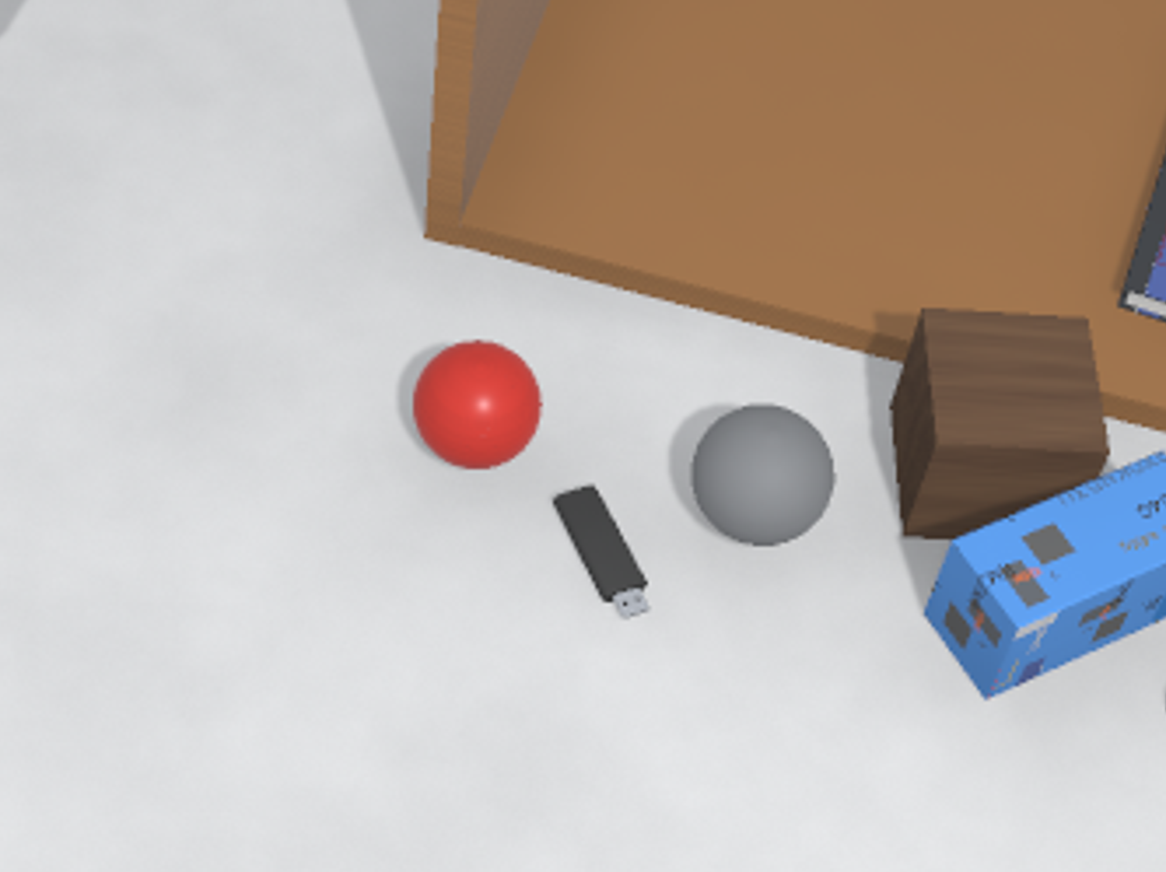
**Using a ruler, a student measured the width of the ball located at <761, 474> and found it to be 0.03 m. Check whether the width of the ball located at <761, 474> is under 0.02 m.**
no

